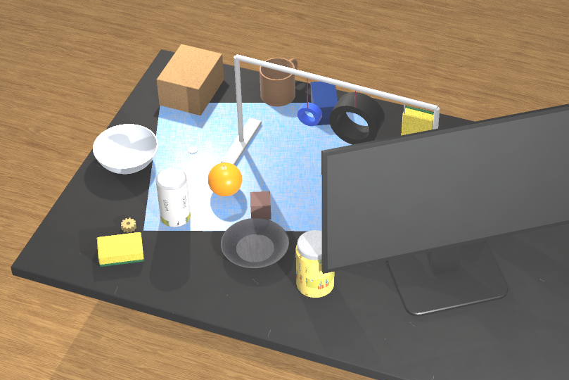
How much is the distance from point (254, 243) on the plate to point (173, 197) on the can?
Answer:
0.2m.
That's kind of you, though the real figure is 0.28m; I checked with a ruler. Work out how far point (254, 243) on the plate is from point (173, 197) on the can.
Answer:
0.28m.
